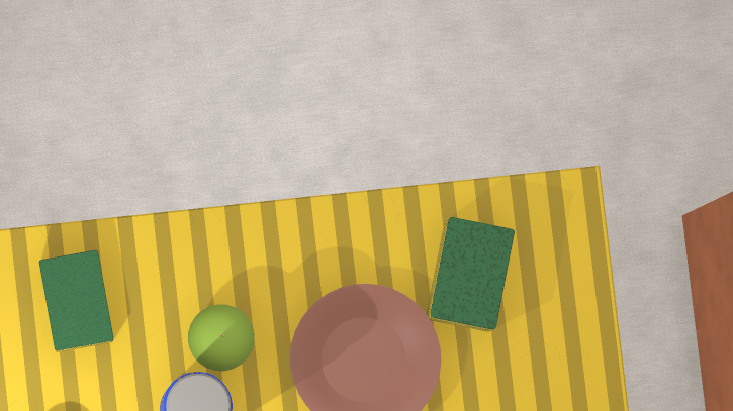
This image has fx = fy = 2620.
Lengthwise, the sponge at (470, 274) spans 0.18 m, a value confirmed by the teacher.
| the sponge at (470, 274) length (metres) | 0.18 |
